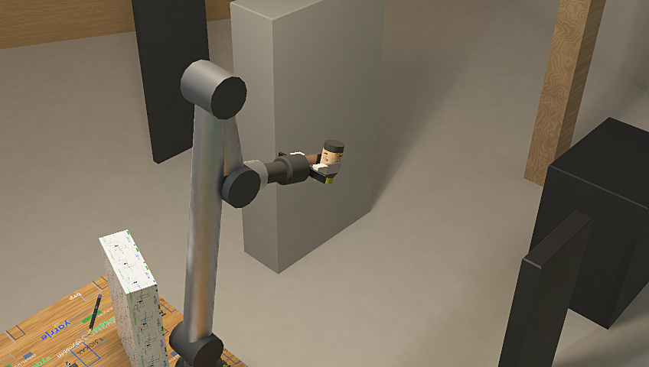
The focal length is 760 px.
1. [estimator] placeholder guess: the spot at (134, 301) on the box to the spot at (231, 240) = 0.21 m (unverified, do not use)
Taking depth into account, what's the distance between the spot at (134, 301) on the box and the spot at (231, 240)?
approximately 1.6 m
